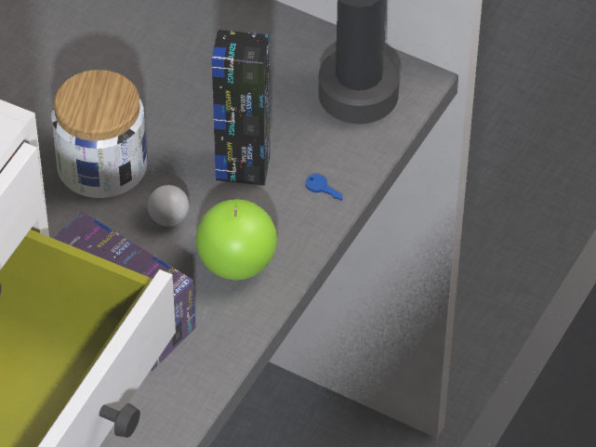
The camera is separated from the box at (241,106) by 2.34 m.
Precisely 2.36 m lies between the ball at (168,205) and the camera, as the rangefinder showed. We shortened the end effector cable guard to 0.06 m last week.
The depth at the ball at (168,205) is 2.36 m.
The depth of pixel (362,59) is 2.42 m.
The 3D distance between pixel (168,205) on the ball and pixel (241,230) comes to 0.1 m.
